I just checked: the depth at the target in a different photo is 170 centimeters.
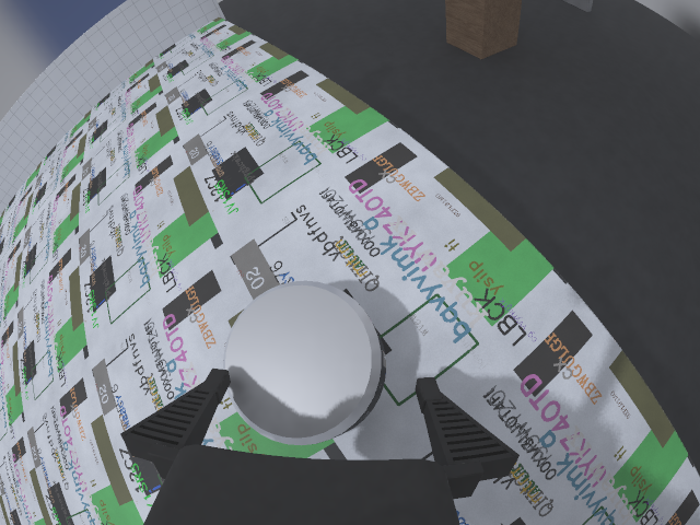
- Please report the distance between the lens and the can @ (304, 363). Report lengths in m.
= 0.147
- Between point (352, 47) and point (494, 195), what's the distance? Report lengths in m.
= 1.265
